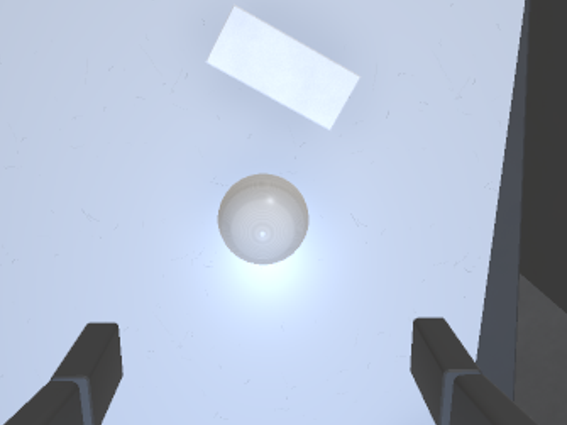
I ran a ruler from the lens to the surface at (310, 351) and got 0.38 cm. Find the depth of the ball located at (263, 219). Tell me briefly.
0.294 m or so.
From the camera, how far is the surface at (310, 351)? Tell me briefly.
I think there's been a mix-up: it looks like 0.382 m, not 0.38 cm.
